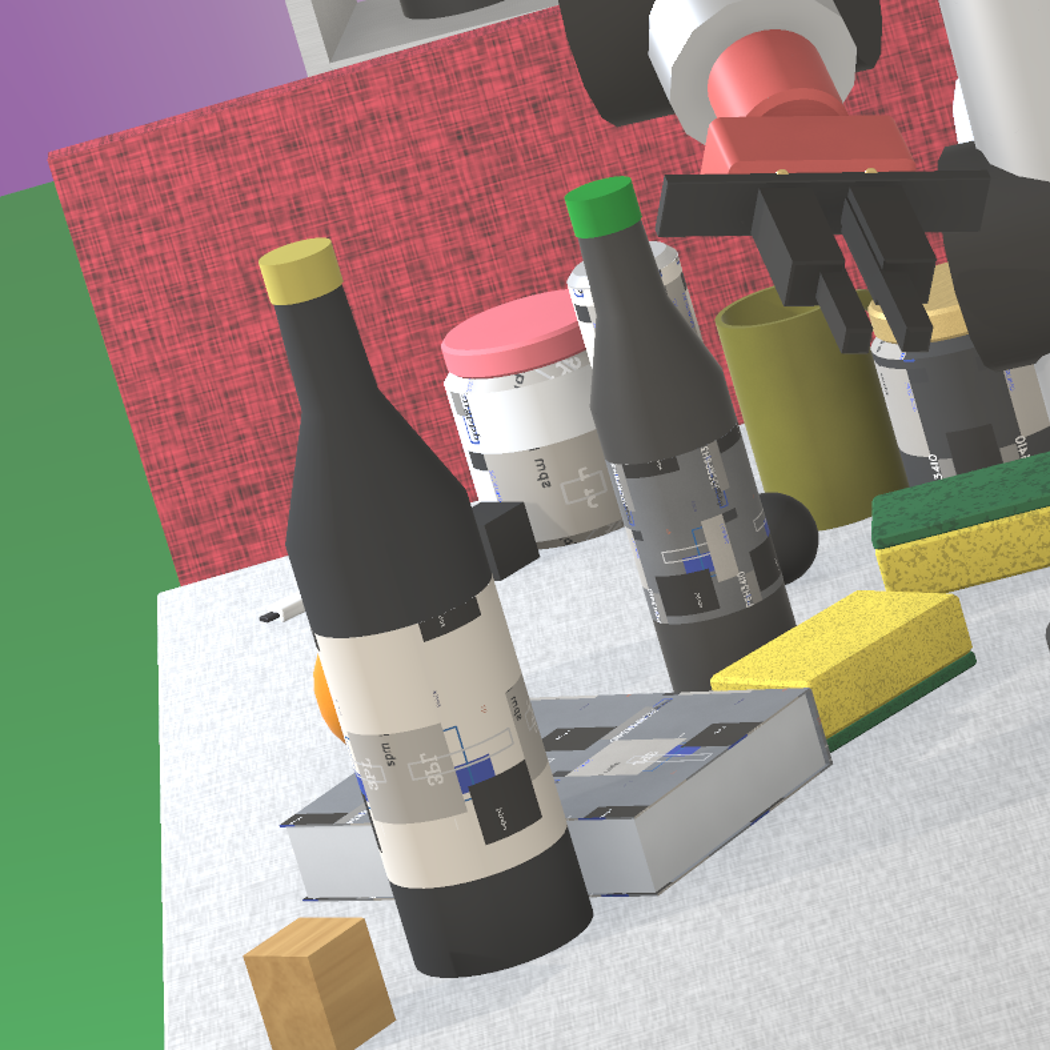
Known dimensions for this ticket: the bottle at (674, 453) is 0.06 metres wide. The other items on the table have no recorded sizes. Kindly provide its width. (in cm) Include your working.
Physical span: about 6.0 cm, as given
There's nothing to calculate: the width is 6.0 cm.
